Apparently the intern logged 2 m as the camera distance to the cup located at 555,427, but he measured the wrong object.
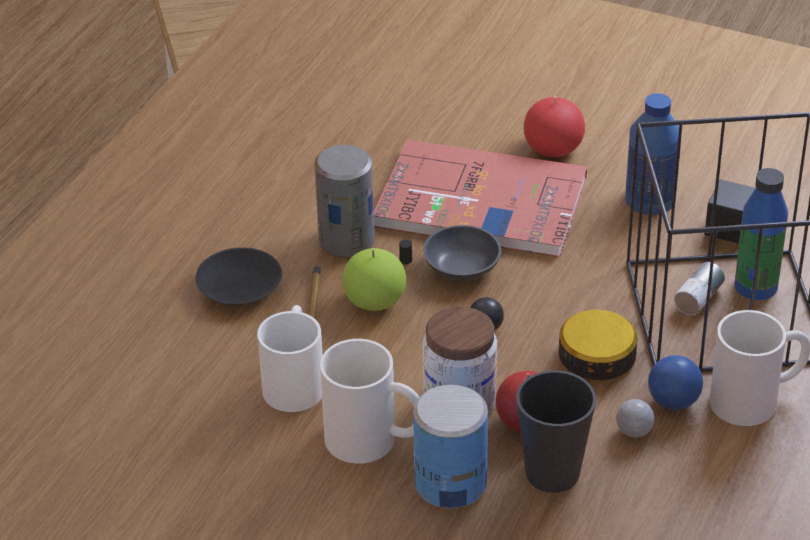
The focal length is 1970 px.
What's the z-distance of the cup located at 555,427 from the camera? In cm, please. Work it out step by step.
Physical size ≈ 6.9 cm
Endpoints: (521, 435), (589, 426)
Size in the image = √((589 - 521)² + (435 - 426)²) = 69 px
Distance = focal length · physical size / size in the image = 1970 · 6.9 / 69 = 197.0 cm
